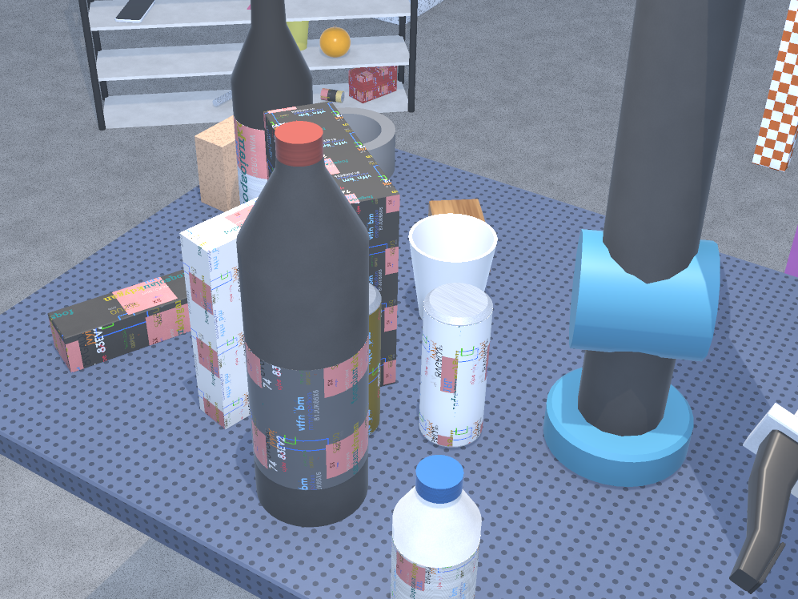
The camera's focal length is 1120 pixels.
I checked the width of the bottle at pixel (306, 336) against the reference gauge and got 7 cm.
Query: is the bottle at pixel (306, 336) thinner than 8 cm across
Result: yes
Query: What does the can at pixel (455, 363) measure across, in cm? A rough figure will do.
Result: about 4 cm
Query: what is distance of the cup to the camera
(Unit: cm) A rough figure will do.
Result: about 87 cm
